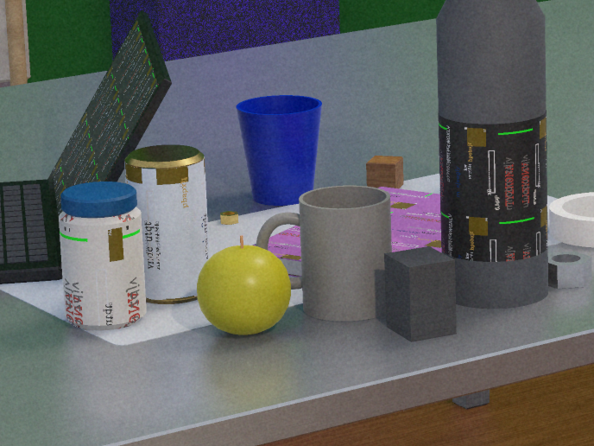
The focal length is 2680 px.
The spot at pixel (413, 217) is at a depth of 2.4 meters.
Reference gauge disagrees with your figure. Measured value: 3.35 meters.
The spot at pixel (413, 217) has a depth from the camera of 3.35 meters.
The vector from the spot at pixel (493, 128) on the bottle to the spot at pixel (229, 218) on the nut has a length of 0.54 meters.
